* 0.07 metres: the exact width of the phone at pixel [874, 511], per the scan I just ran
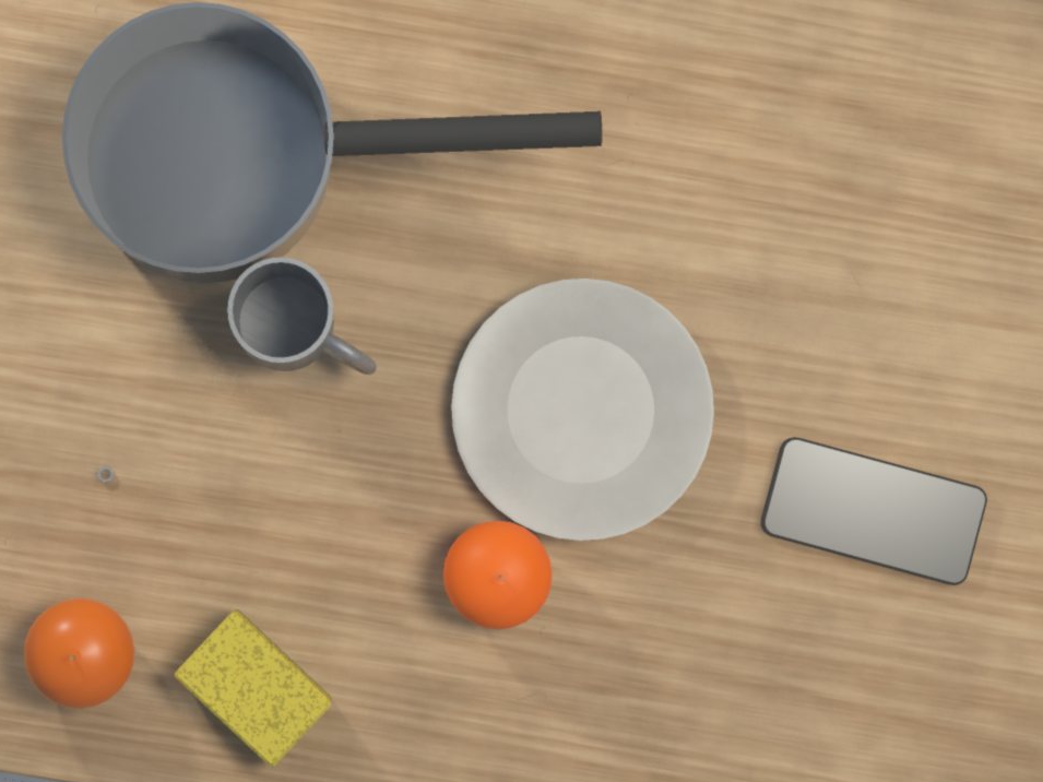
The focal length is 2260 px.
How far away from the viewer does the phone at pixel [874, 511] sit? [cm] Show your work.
Physical size = 7.0 cm (from the question)
Edges: (860, 559), (887, 462)
Apparent size = sqrt((887 - 860)^2 + (559 - 462)^2) = 101 px
Distance from the camera = focal length * physical size / apparent size = 2260 * 7.0 / 101 = 156.6 cm
